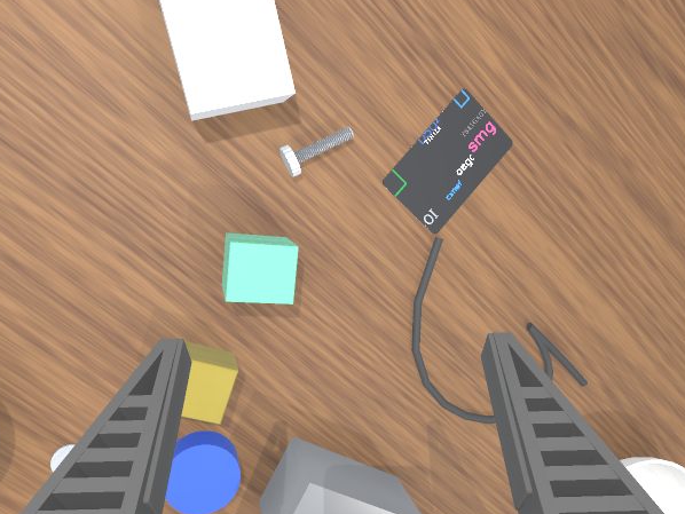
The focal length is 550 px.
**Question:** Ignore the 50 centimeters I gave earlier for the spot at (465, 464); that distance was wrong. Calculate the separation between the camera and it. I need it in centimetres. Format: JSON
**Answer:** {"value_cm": 41.6}

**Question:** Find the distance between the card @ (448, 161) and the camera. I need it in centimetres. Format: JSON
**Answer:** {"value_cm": 37.4}

